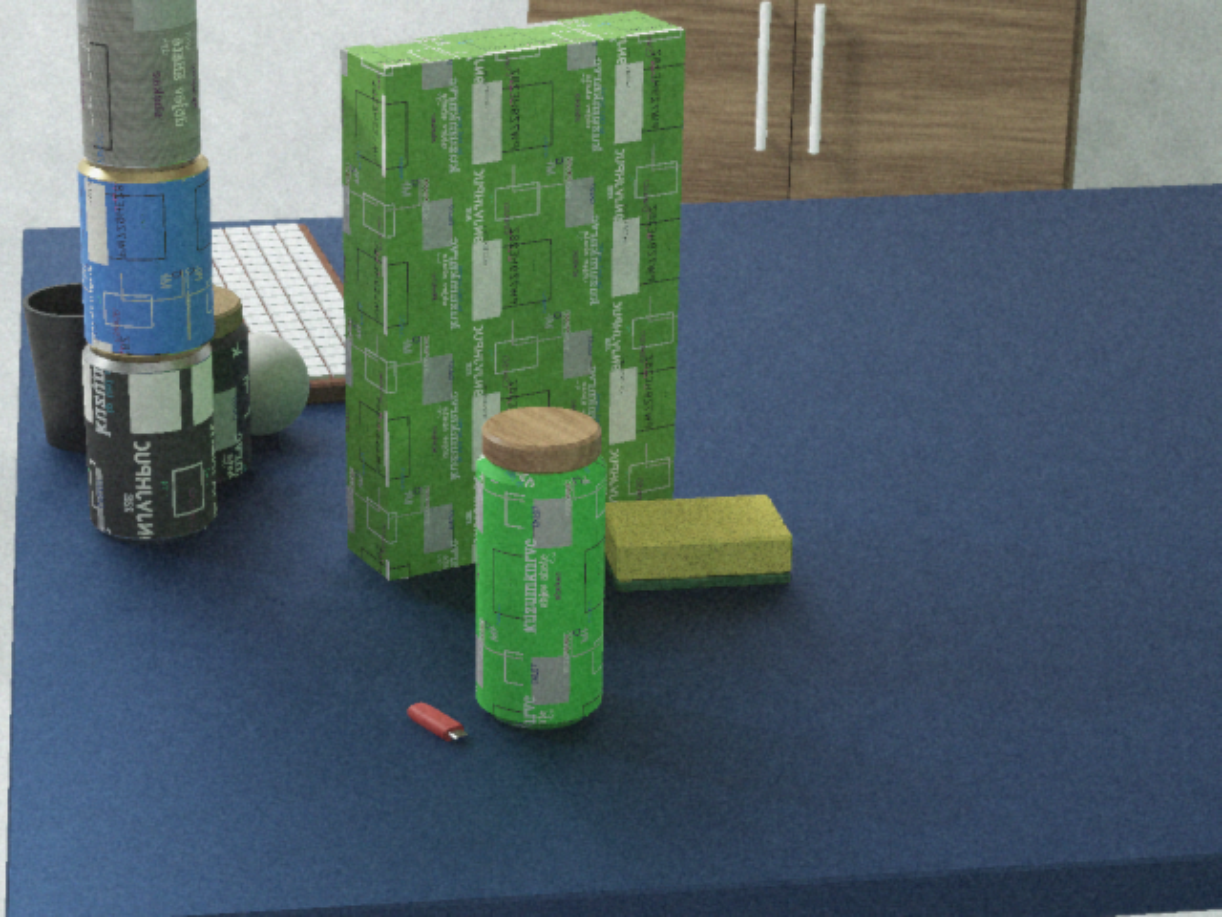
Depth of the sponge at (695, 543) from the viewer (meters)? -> around 1.69 metres
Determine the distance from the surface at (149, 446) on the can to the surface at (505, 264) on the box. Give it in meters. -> around 0.23 metres
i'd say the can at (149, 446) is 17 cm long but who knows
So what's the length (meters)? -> around 0.11 metres
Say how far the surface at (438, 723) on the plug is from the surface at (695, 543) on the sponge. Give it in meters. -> around 0.23 metres
